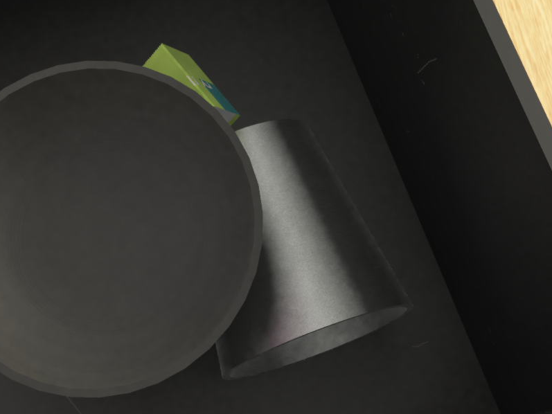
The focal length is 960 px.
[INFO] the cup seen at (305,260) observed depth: 370 mm
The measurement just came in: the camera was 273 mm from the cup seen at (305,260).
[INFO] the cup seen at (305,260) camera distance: 273 mm
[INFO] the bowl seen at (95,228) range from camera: 278 mm
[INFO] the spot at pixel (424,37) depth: 269 mm
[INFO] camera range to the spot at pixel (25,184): 279 mm
